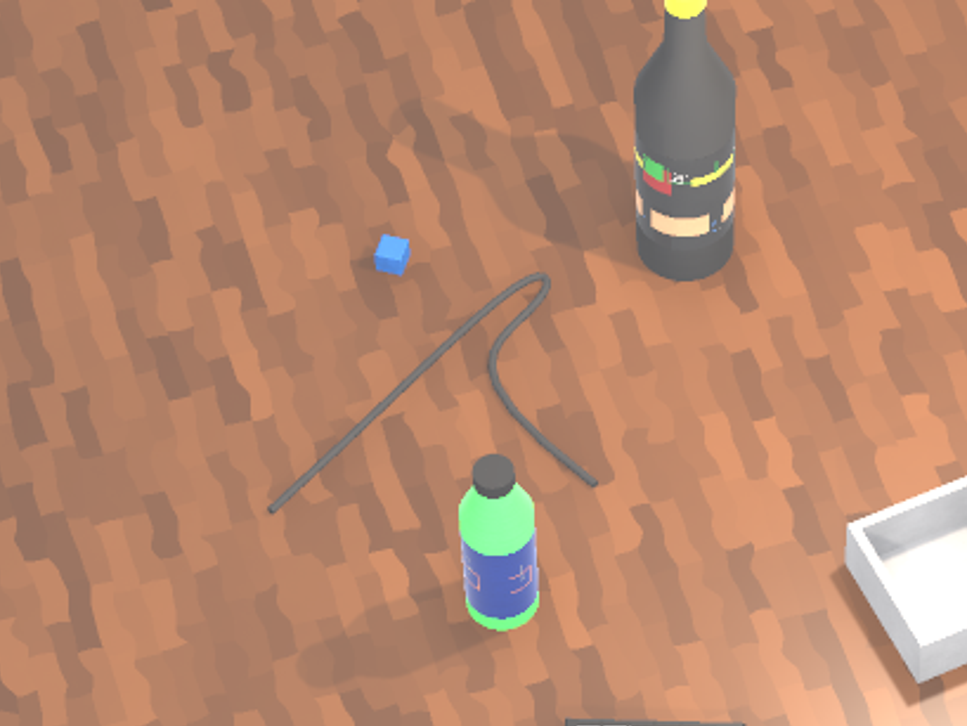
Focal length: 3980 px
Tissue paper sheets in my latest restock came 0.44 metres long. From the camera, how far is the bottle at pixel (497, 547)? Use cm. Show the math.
Physical span: about 5.4 cm
Opposite edges: (461, 544), (536, 538)
Span in the image = sqrt((536 - 461)^2 + (544 - 538)^2) = 75 px
Depth = focal length * physical span / span in the image = 3980 * 5.4 / 75 = 286.6 cm
